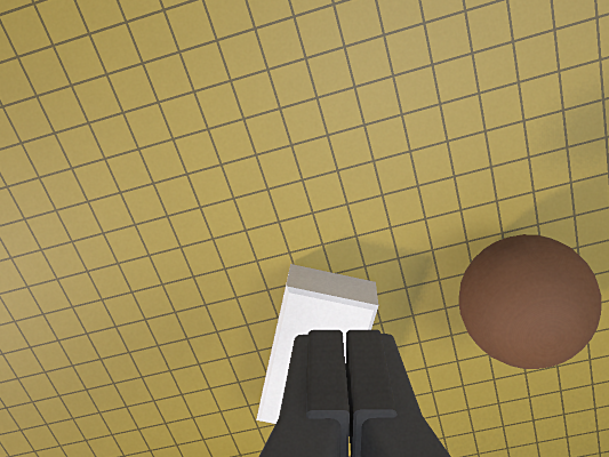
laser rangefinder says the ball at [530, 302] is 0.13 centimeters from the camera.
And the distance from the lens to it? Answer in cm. Roughly 13.8 centimeters. The 0.13 centimeters figure must have the wrong number or unit.
